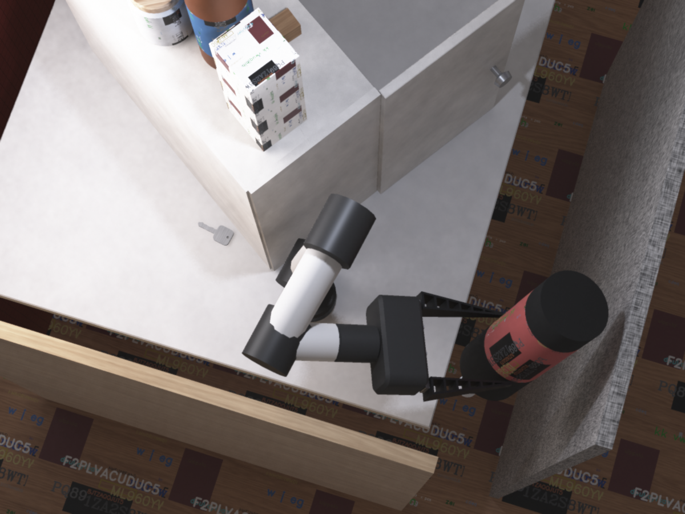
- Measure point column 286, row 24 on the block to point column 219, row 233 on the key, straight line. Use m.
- 0.49 m
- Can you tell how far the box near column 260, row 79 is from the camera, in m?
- 1.34 m
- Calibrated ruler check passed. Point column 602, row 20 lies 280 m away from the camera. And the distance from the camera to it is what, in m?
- 280 m can't be right. It looks like about 2.89 m.
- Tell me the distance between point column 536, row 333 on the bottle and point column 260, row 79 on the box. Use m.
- 0.43 m
